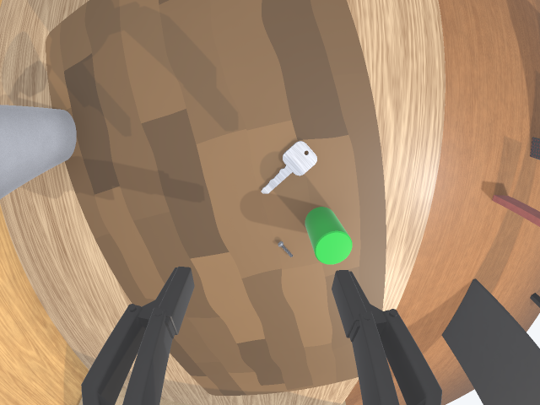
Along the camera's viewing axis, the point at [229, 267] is 24 cm out.
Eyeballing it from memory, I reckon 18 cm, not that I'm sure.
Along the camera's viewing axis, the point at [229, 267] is 24 cm out.
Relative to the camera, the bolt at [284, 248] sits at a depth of 22 cm.
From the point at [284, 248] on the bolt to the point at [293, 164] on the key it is 8 cm.
